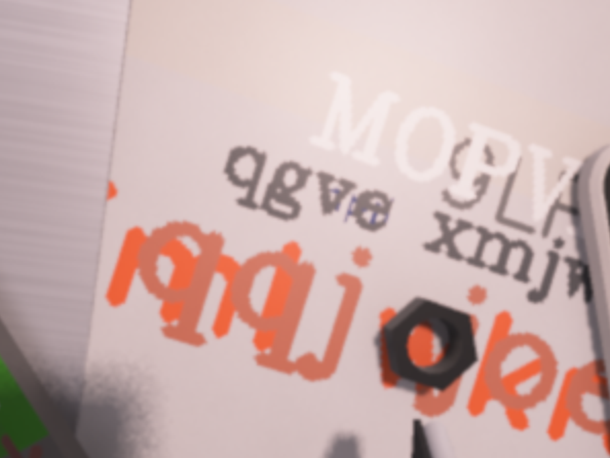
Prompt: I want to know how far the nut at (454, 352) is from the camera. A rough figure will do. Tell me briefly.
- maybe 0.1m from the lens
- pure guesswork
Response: Estimated at 0.13m.

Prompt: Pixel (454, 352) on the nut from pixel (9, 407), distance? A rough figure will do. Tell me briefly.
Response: My estimate is 0.08m.

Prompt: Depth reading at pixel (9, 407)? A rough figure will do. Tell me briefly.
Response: Roughly 0.12m.

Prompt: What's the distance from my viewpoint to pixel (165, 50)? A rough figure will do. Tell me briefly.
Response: Roughly 0.14m.

